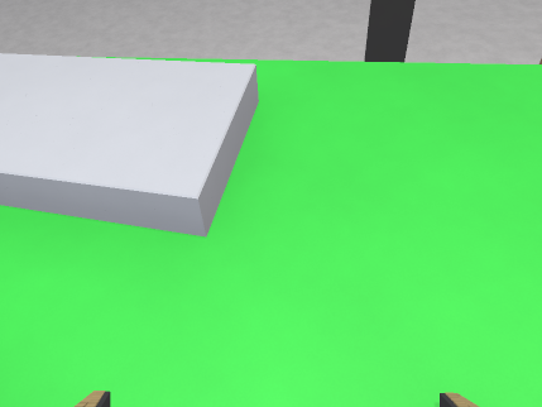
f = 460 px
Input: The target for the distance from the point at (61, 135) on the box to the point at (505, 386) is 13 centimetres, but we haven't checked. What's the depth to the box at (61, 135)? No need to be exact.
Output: 23 centimetres.
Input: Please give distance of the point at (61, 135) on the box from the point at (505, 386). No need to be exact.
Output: 22 centimetres.
